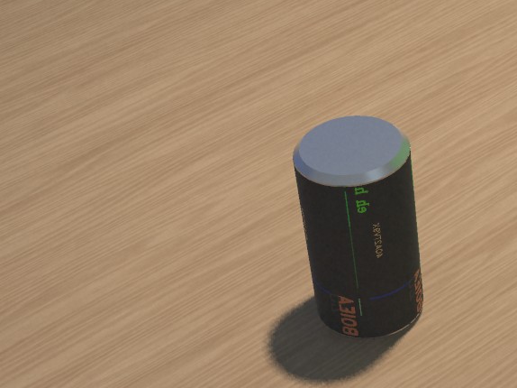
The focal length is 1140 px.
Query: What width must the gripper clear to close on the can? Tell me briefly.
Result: Around 2.5 inches across.
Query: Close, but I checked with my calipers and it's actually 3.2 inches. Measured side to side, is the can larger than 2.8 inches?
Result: Yes
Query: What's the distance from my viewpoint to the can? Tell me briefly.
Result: The depth is 31.7 inches.
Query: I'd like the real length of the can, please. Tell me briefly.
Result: It's 6.7 inches long.
